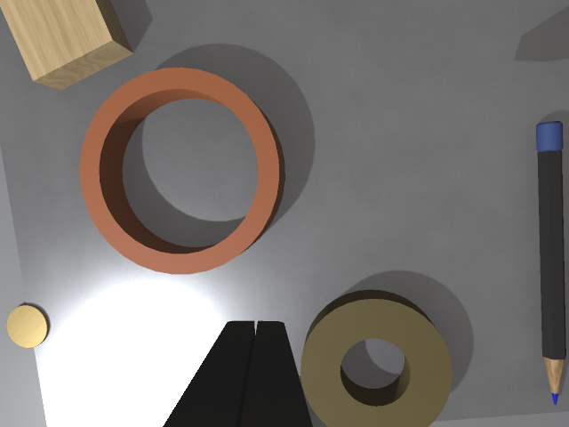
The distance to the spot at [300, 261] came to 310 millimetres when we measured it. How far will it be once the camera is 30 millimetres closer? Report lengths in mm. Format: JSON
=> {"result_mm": 280}
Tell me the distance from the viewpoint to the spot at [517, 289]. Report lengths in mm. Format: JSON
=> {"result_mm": 295}
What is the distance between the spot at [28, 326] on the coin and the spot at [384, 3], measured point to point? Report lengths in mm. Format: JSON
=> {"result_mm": 325}
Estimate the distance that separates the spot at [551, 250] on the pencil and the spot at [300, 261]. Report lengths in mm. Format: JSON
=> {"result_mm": 151}
